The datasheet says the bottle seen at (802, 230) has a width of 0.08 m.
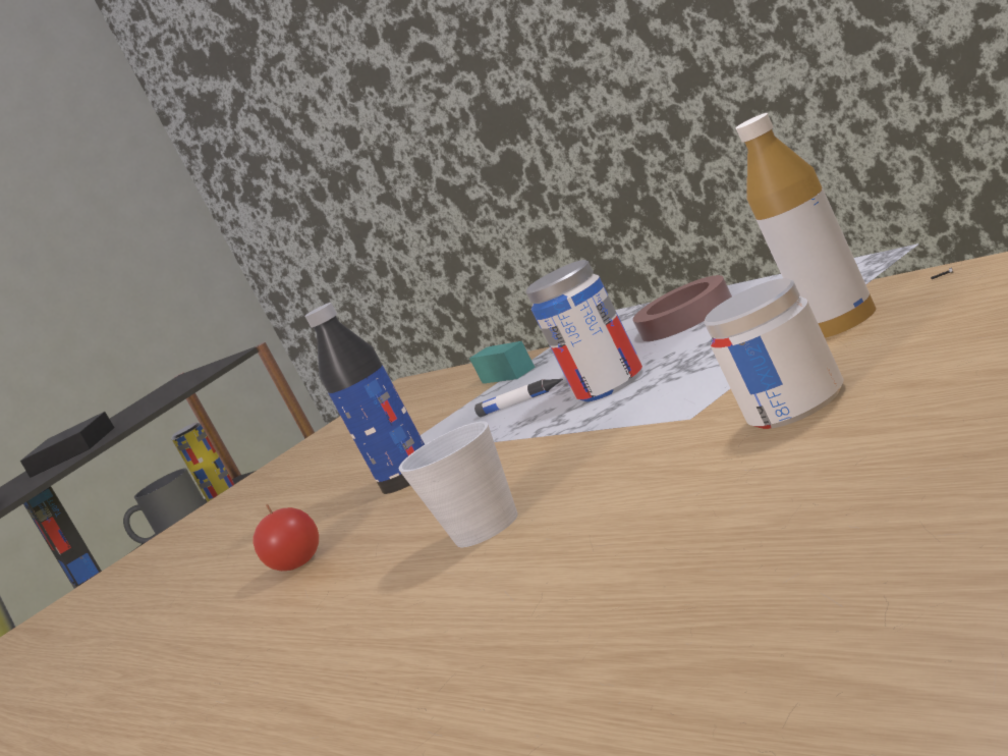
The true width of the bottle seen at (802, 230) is 0.08 m.
